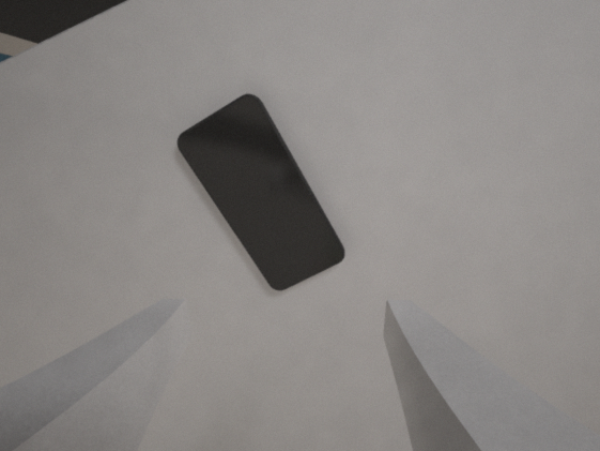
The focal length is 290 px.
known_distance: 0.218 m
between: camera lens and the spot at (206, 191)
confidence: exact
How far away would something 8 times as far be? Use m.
1.744 m.
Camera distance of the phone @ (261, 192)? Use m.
~0.214 m.
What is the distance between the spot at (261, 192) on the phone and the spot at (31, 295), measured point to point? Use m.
~0.227 m.
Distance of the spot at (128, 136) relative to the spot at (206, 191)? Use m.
~0.068 m.
